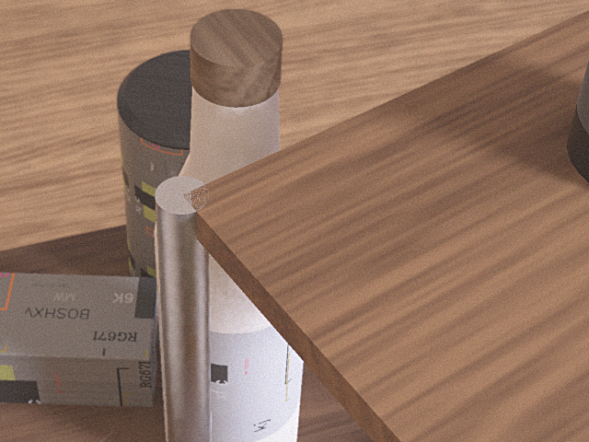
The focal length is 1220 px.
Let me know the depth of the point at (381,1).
Measured from the camera, the point at (381,1) is 225.8 cm away.
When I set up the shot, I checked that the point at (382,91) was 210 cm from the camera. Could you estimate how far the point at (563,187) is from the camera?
The range from the camera to the point at (563,187) is 35.8 cm.
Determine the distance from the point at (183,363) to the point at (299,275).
Between the point at (183,363) and the point at (299,275), the distance is 8 cm.
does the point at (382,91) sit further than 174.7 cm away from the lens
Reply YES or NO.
YES
